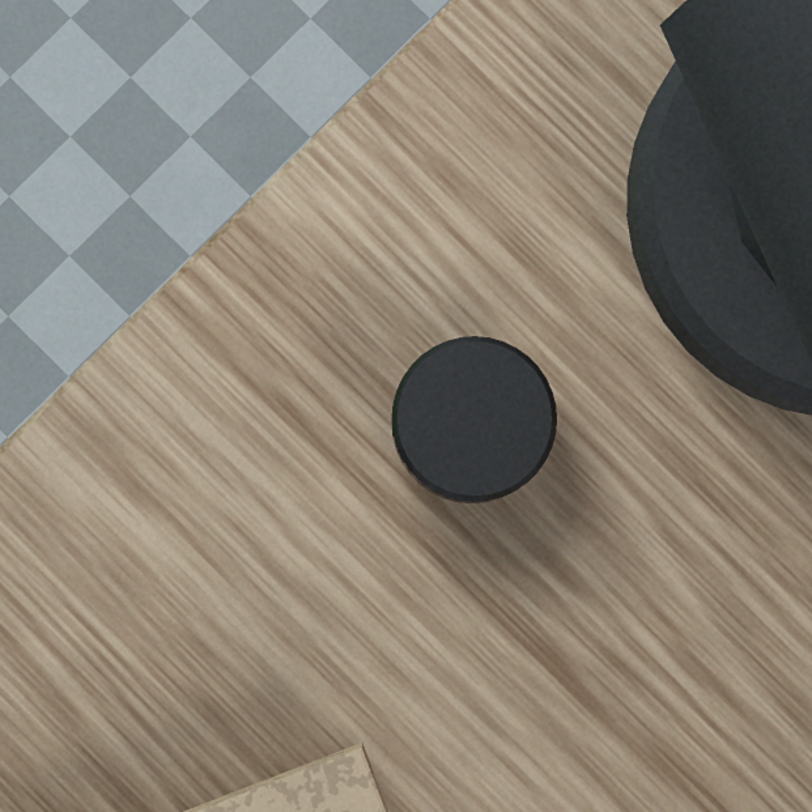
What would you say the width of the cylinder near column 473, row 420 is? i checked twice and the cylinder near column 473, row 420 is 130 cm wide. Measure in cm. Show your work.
130 cm can't be right, so I'll go by the picture.
Depth ≈ 70.9 cm
Edge pixels: (391, 419), (556, 419)
Size in the image = 556 - 391 = 165 px
Focal length ≈ 2900 px
Physical size = depth × size in the image / focal length = 70.9 × 165 / 2900 = 4.0 cm
